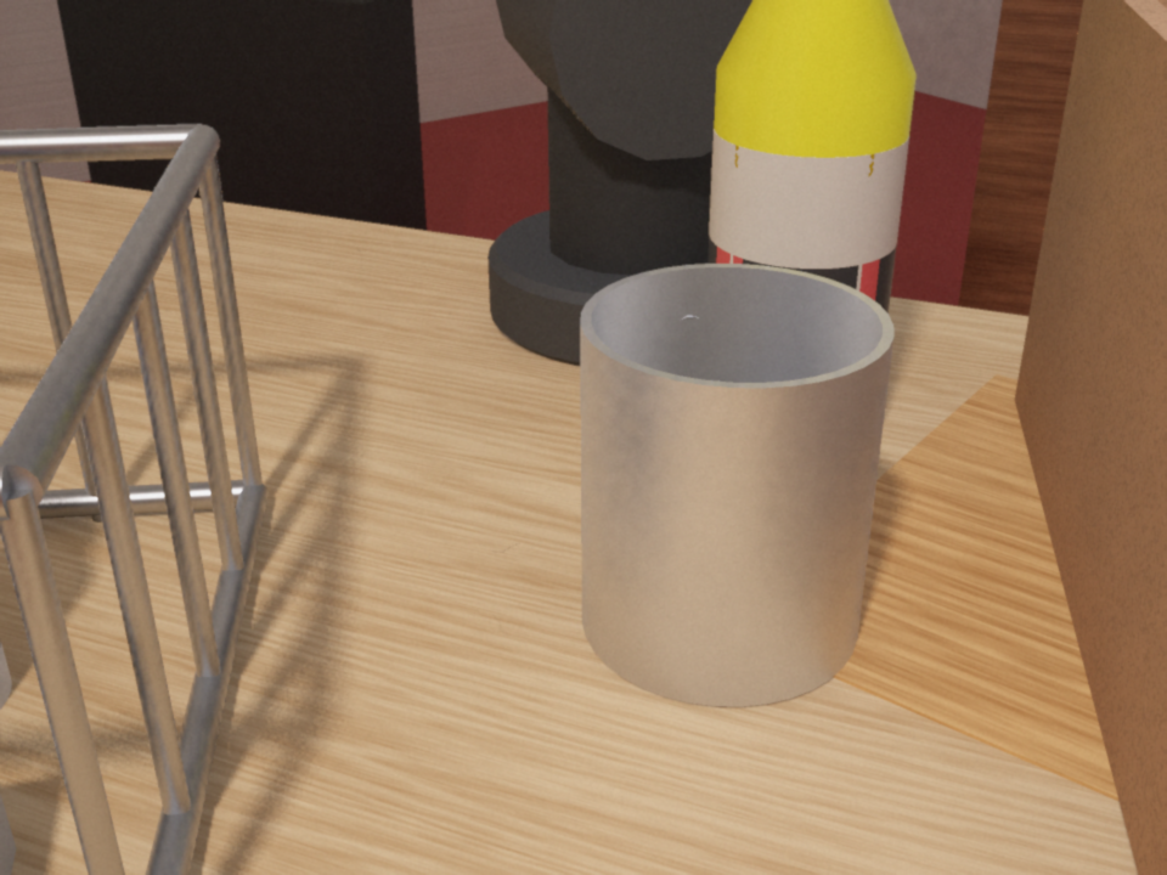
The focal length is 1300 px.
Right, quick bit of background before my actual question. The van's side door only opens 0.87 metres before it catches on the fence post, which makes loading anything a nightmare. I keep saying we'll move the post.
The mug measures 0.082 metres across.
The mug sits 0.333 metres from the camera.
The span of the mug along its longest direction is 0.131 metres.
